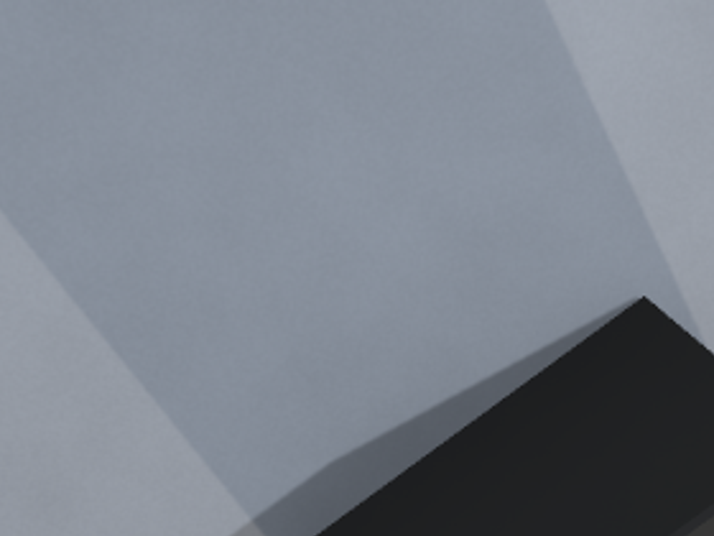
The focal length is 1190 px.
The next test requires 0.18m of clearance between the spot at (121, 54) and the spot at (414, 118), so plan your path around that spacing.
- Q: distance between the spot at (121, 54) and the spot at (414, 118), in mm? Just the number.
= 41
